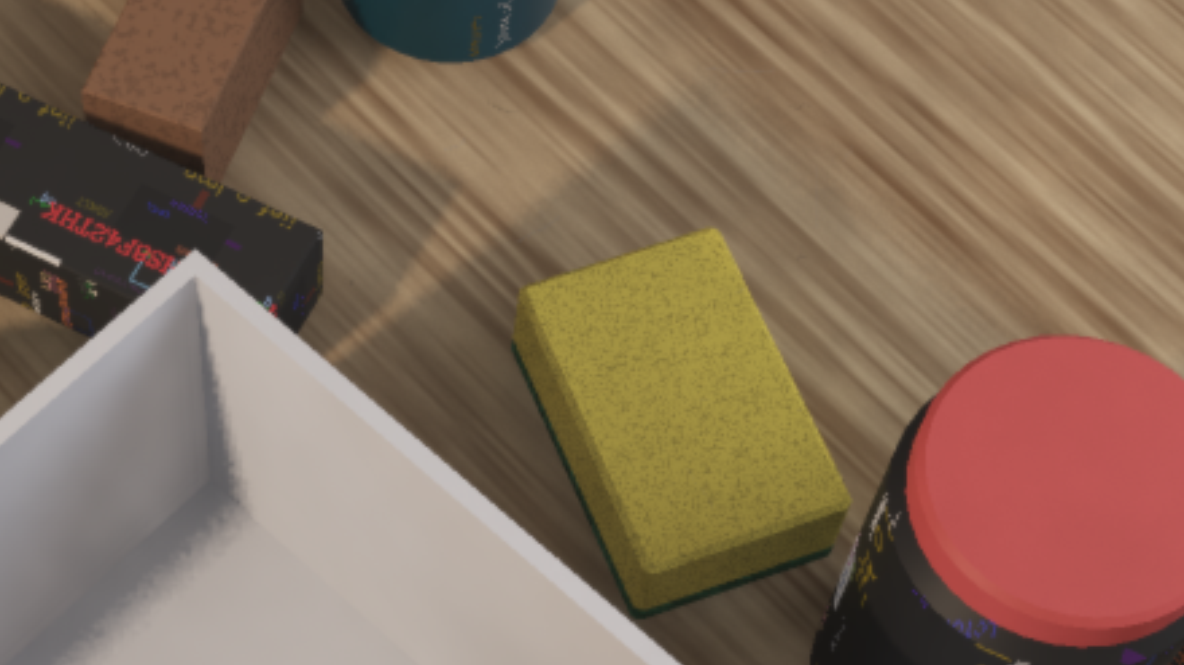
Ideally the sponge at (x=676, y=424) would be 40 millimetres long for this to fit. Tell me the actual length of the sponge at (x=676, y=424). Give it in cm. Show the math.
Depth ~ 78.8 cm
Edges: (607, 260), (751, 580)
Span in the image = sqrt((751 - 607)**2 + (580 - 260)**2) = 351 px
Focal length ~ 2730 px
Real span = depth * span in the image / focal length = 78.8 * 351 / 2730 = 10.1 cm
